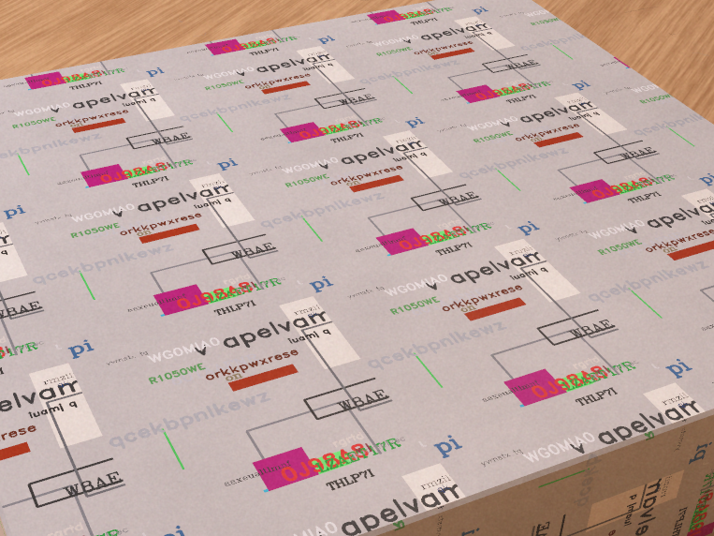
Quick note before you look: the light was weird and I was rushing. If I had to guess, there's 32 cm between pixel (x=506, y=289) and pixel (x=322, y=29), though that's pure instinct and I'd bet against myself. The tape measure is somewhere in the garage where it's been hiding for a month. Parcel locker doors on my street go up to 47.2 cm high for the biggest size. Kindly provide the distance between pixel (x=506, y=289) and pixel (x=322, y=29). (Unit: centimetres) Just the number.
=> 14.1
